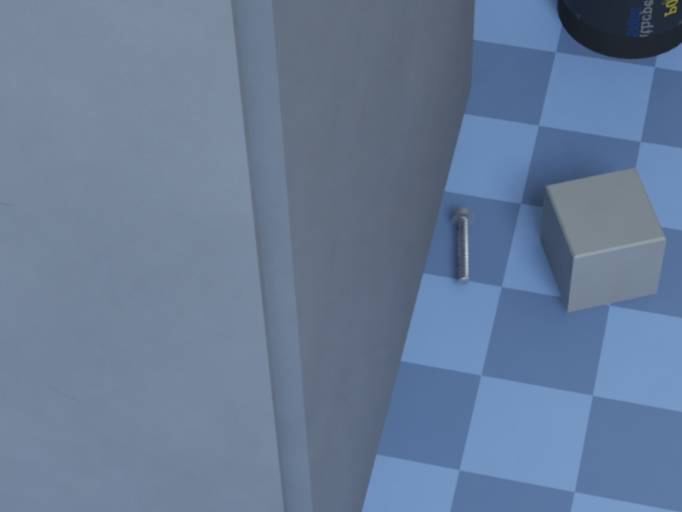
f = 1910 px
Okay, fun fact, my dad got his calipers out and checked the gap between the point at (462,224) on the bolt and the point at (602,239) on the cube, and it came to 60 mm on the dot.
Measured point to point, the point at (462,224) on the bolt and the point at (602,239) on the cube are 60 mm apart.
